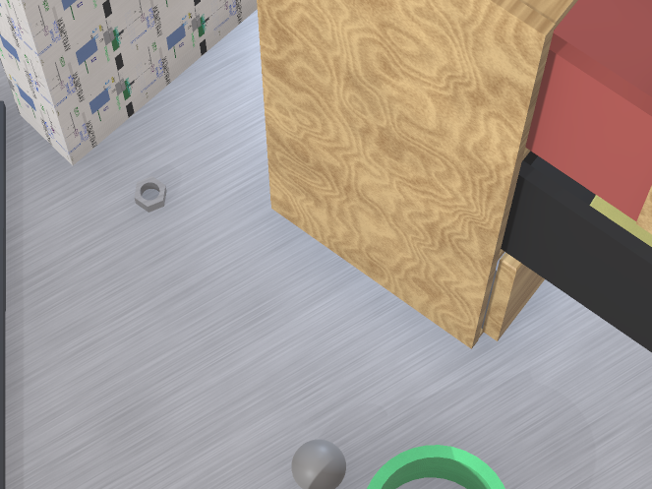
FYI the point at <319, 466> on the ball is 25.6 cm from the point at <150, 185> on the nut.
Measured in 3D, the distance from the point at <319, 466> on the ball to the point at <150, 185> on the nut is 25.6 cm.
